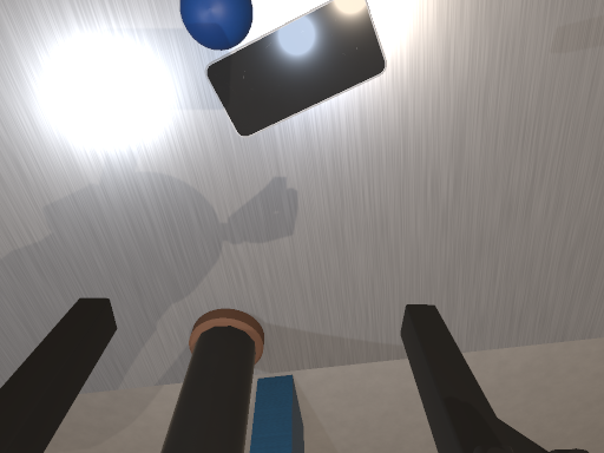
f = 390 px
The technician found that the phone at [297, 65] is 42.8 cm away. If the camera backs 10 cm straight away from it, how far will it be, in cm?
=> 52.8 cm.
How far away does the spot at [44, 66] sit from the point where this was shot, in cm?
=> Approximately 43.5 cm.
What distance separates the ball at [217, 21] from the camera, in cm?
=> Approximately 35.6 cm.
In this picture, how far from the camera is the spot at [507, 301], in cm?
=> Approximately 60 cm.
